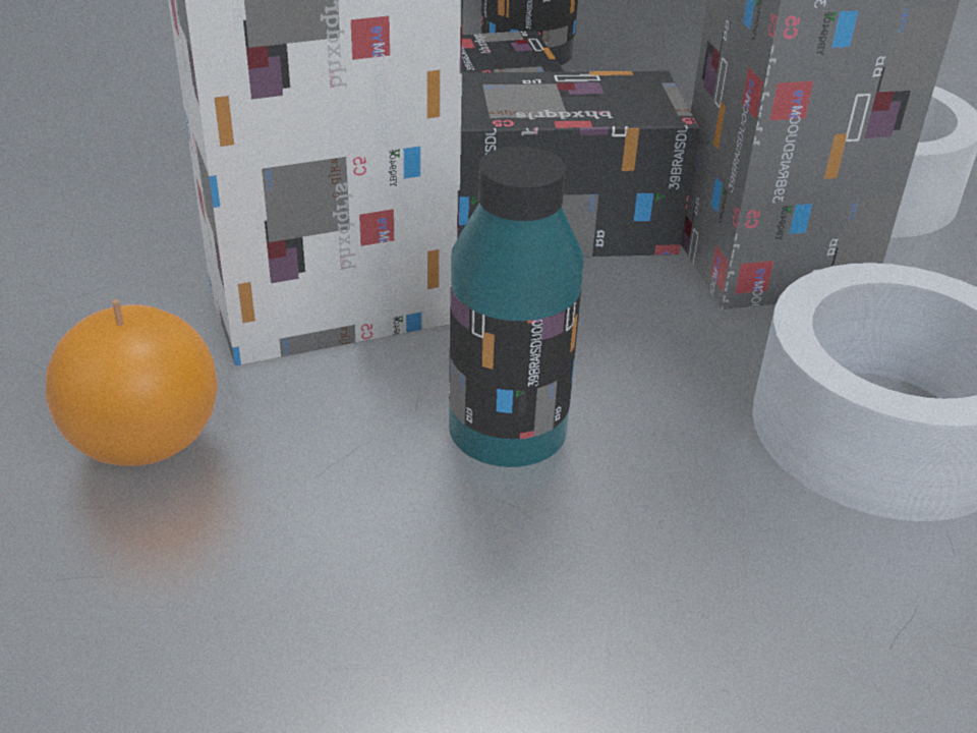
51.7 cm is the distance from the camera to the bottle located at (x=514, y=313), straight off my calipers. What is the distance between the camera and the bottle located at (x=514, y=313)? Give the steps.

Depth = 51.7 cm (your figure)
No estimate is needed, so the answer is 51.7 cm.
